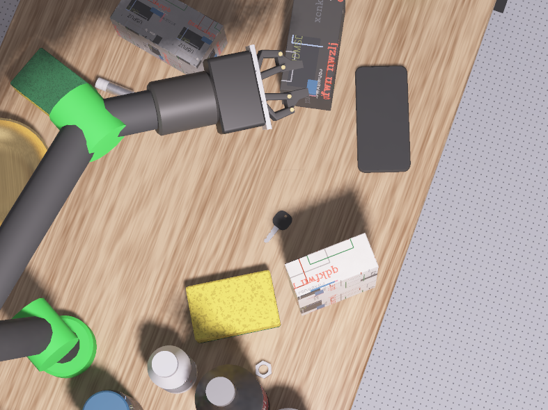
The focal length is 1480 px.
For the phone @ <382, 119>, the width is 0.07 m.
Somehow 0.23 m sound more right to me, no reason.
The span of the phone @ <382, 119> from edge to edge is 0.07 m.
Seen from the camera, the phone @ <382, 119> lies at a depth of 1.92 m.
